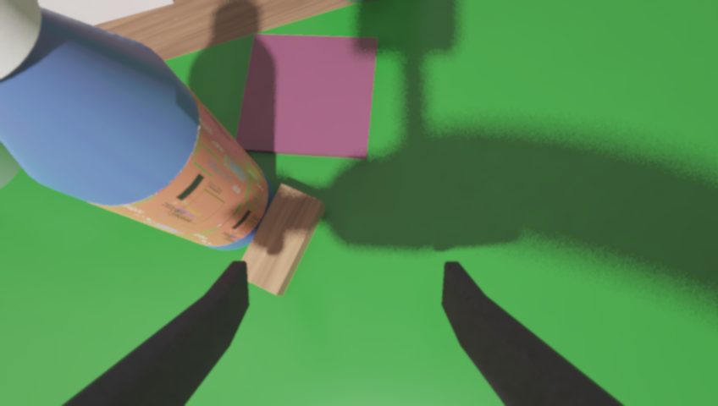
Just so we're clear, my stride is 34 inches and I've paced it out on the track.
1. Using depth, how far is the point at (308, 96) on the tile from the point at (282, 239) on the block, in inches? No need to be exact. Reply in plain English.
approx 4 inches
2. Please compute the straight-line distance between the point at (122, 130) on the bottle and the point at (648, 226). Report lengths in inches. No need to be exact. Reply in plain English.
Around 10 inches.
